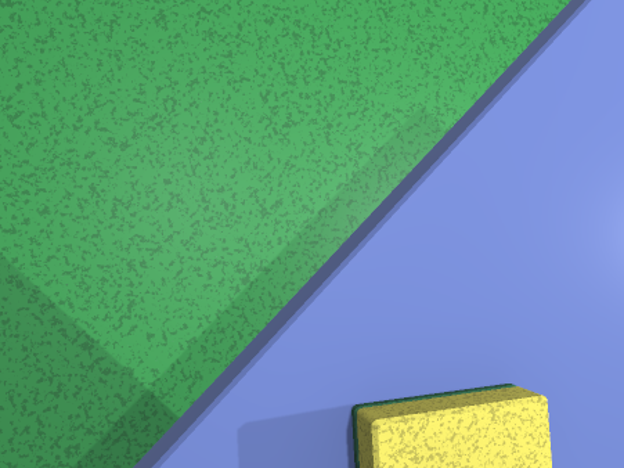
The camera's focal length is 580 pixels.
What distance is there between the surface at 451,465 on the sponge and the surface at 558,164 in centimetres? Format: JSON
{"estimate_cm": 16.3}
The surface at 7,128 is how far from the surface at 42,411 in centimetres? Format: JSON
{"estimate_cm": 50.4}
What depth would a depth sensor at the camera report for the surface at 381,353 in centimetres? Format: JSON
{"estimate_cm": 27.8}
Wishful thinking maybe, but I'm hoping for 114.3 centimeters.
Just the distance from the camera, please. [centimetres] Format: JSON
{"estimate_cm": 27.8}
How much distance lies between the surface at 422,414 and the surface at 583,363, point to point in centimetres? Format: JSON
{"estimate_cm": 11}
